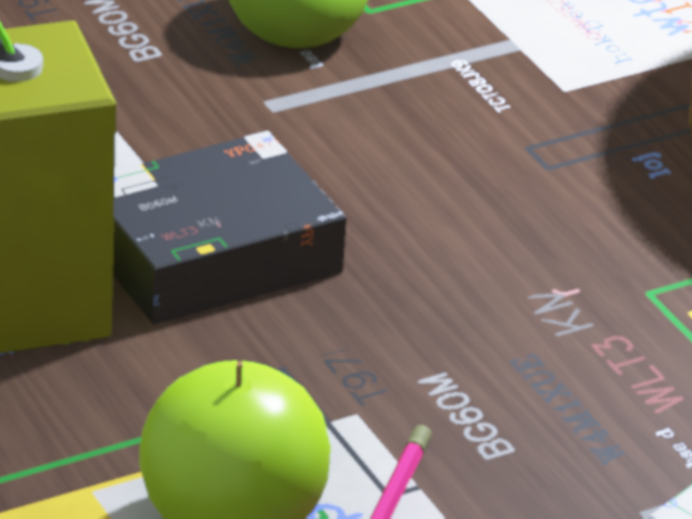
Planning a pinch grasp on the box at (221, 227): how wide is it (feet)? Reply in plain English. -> For the box at (221, 227), the width is 0.3 feet.
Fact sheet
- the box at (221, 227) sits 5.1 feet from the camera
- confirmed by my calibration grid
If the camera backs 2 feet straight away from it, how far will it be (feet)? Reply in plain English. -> That comes to 7.1 feet.
